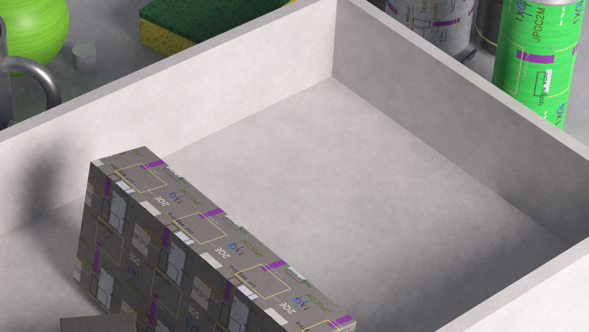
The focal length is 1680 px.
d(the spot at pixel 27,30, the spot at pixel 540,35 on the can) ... 34.9 centimeters.
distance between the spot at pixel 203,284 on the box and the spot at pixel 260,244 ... 4.1 centimeters.
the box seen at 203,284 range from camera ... 92.6 centimeters.
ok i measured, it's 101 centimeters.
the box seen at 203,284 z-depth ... 101 centimeters.
